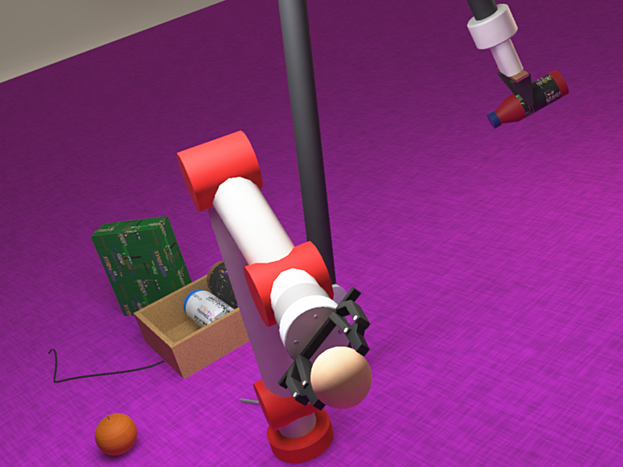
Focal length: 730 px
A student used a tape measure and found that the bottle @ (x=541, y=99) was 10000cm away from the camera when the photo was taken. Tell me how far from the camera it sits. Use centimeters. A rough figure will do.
Roughly 129cm. The 10000cm figure must have the wrong number or unit.
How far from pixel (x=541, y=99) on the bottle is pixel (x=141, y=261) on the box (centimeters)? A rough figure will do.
89cm
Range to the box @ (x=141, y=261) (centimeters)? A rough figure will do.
160cm
